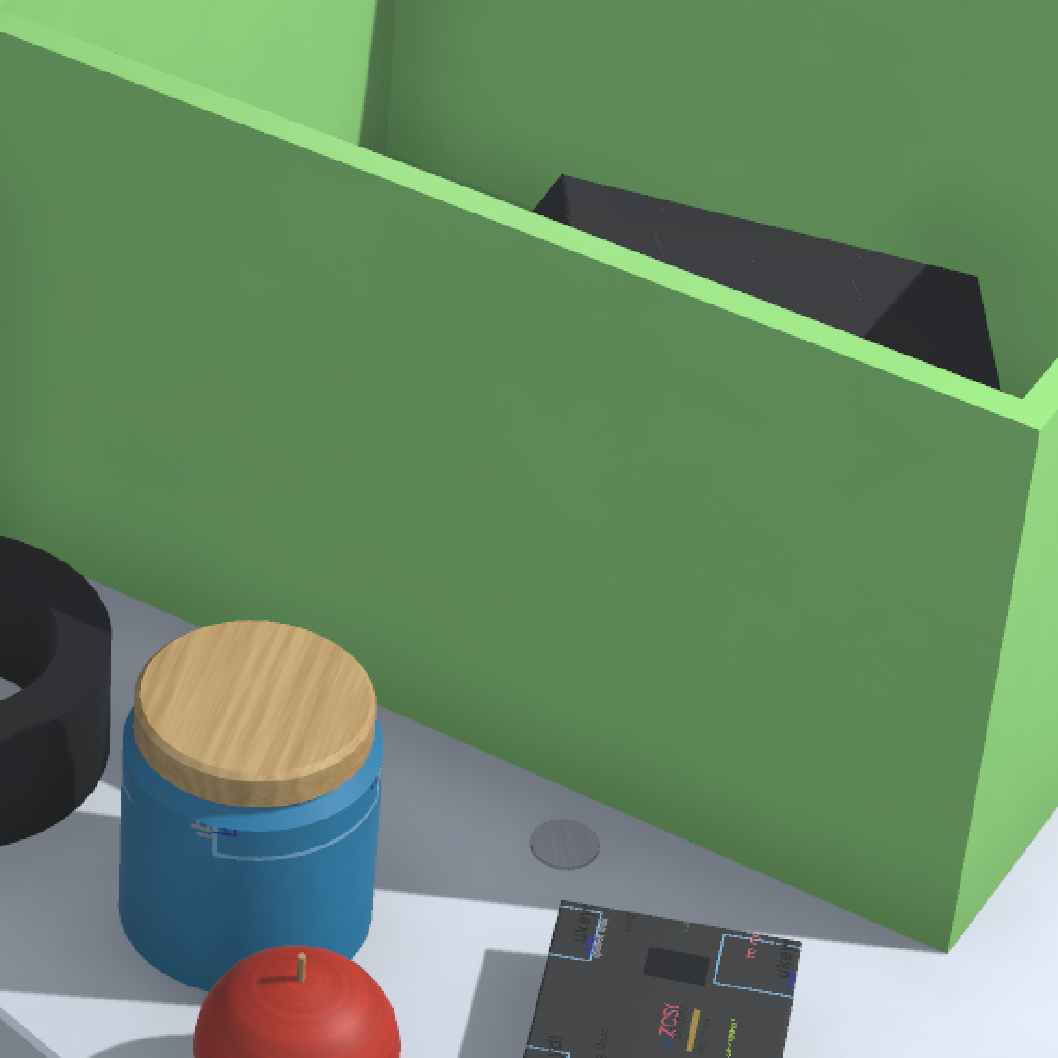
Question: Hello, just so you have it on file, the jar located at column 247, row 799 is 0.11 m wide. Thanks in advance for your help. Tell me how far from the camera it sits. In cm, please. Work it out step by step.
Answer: Real span ≈ 11.0 cm, as given
Edges: (120, 802), (378, 809)
Span in pixels = sqrt((378 - 120)^2 + (809 - 802)^2) = 258 px
Focal length ≈ 4730 px
Depth = focal length * real span / span in pixels = 4730 * 11.0 / 258 = 201.7 cm
